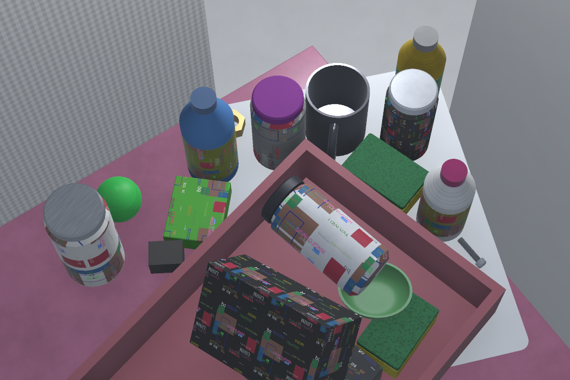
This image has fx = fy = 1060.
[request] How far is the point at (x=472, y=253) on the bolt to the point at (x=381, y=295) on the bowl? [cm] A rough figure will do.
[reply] My estimate is 14 cm.
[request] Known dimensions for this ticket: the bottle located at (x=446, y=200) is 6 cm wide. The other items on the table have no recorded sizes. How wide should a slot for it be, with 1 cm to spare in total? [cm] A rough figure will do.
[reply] That comes to 7 cm.
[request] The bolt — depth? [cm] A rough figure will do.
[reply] The camera is 131 cm from the bolt.
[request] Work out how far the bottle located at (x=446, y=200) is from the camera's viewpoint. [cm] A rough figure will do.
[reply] It's 124 cm away.
